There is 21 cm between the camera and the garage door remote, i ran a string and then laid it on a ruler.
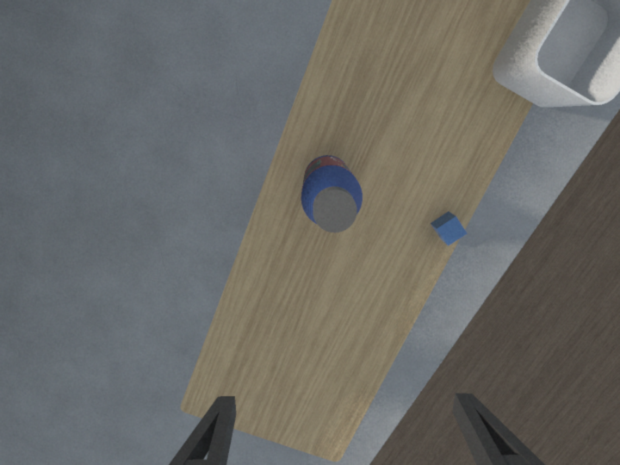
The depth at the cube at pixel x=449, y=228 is 39.8 cm.
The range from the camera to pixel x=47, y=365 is 47.4 cm.
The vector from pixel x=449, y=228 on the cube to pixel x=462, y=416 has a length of 33.1 cm.
